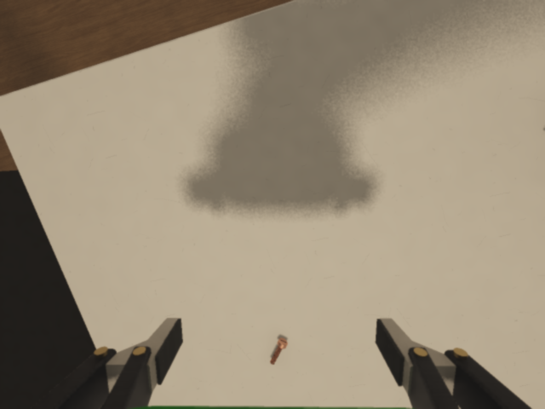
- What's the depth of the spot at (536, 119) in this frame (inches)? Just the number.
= 8.5
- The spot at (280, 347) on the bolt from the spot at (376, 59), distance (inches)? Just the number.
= 10.3
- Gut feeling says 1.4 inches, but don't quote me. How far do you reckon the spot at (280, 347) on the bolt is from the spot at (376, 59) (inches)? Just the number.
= 10.3
